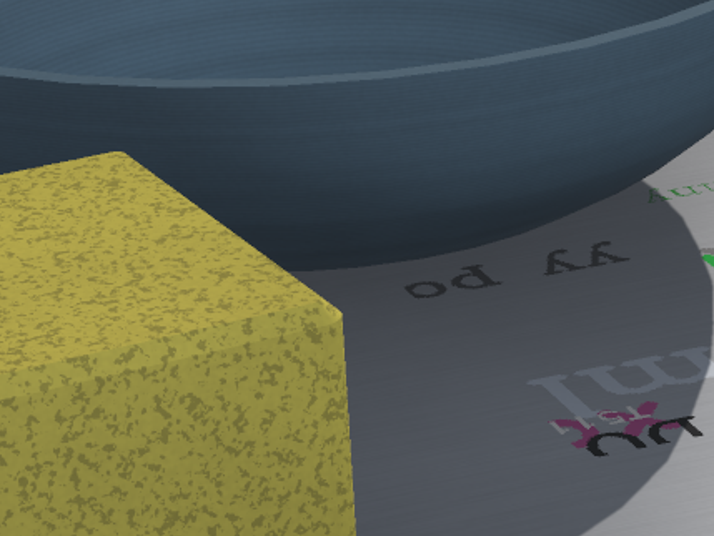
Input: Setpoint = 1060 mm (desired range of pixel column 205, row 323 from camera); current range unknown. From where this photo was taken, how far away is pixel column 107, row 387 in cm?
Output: 38.9 cm
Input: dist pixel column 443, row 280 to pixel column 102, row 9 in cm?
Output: 10 cm
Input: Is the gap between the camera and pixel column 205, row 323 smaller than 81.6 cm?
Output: Yep
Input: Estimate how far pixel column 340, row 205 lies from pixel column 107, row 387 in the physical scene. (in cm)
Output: 8.7 cm
